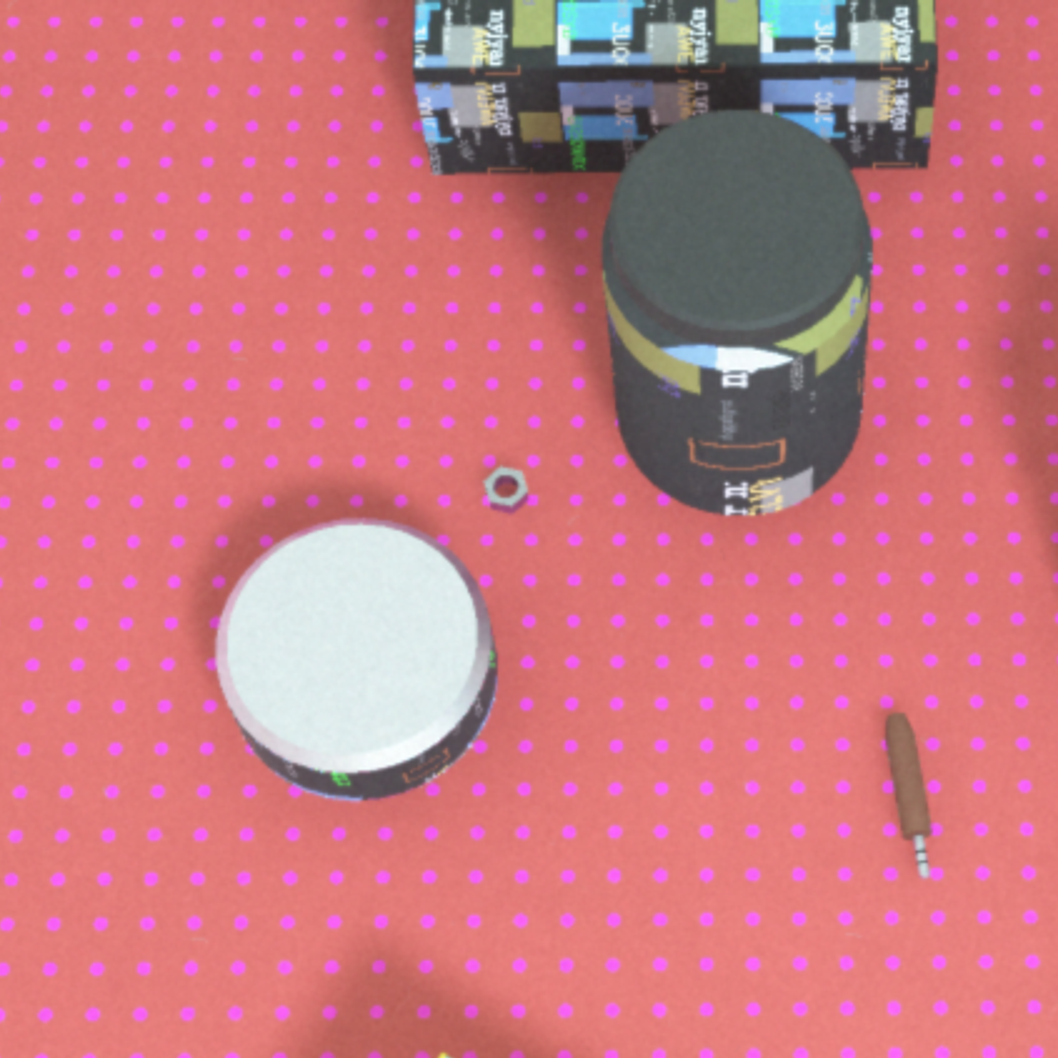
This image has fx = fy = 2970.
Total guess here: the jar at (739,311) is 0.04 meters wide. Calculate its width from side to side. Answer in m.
0.08 meters.
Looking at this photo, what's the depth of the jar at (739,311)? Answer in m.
0.86 meters.
